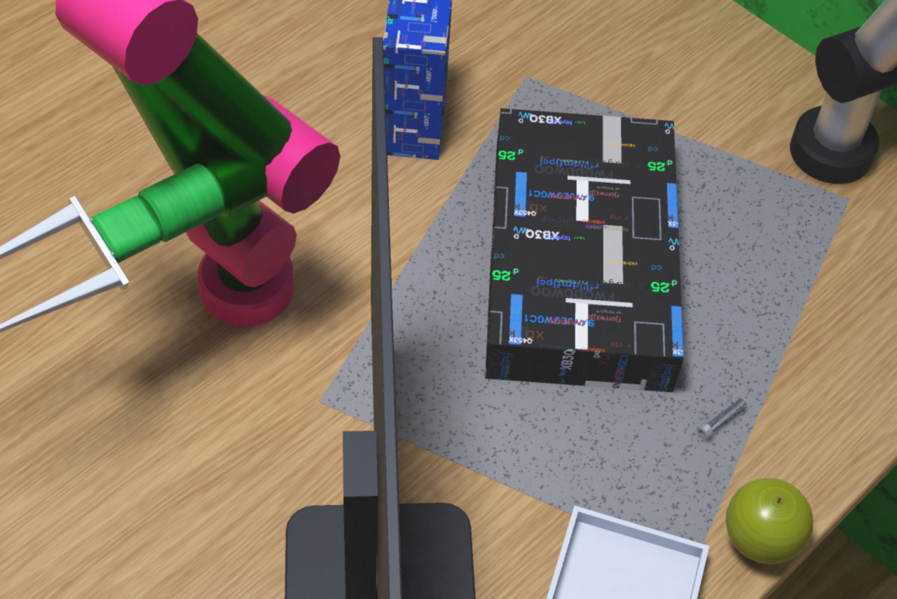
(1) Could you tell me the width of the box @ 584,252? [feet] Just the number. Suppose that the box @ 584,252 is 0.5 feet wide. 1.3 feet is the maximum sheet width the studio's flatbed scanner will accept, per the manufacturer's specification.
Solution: 0.5
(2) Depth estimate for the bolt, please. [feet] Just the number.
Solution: 3.9
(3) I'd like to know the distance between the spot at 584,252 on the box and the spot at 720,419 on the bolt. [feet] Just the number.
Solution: 0.6
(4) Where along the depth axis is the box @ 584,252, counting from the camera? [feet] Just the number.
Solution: 4
